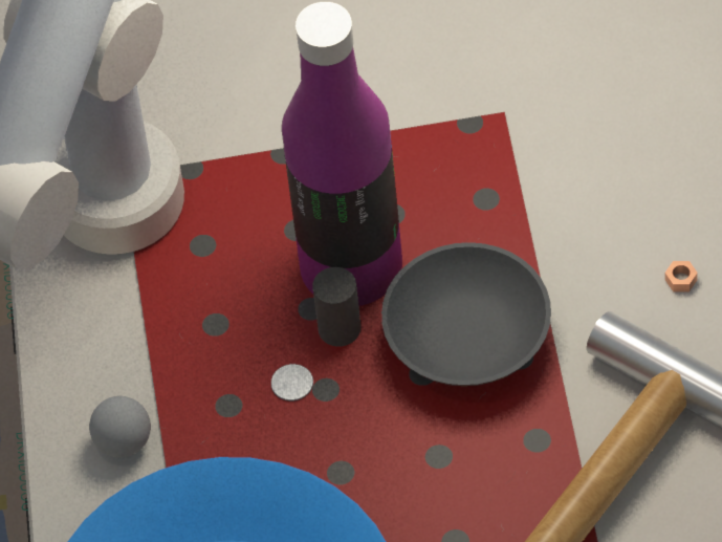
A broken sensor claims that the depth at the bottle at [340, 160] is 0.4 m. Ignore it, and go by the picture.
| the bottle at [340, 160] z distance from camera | 2.27 m |
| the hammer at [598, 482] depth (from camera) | 2.28 m |
